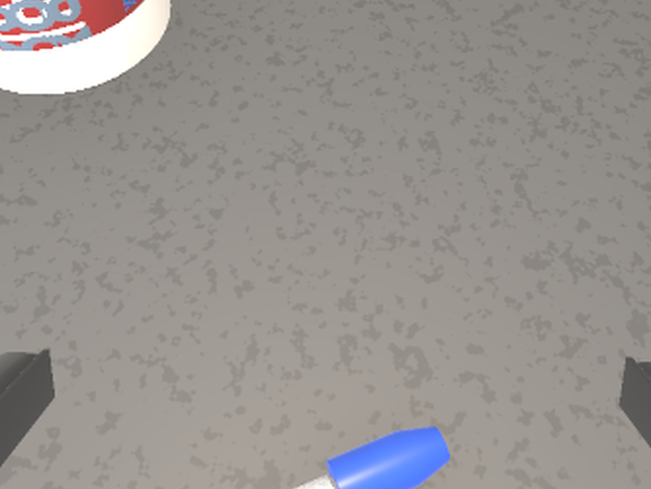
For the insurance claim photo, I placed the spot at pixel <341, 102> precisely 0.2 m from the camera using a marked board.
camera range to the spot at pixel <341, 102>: 0.2 m
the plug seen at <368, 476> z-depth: 0.136 m
